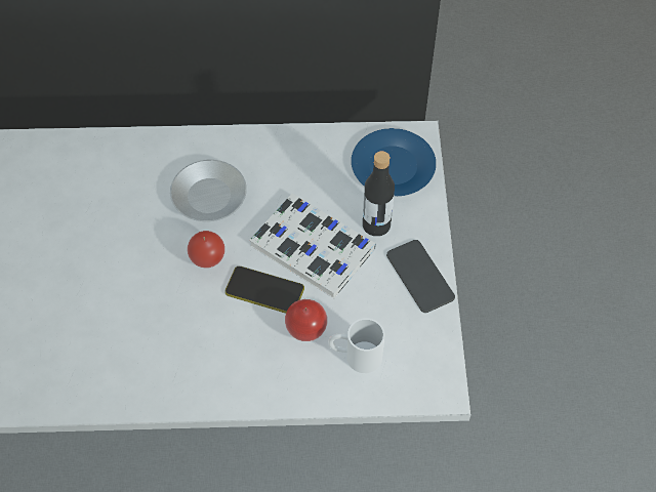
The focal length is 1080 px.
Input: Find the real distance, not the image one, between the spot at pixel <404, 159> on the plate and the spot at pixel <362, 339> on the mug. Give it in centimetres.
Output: about 46 centimetres
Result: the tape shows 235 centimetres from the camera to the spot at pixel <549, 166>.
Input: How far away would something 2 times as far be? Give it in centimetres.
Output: 470 centimetres
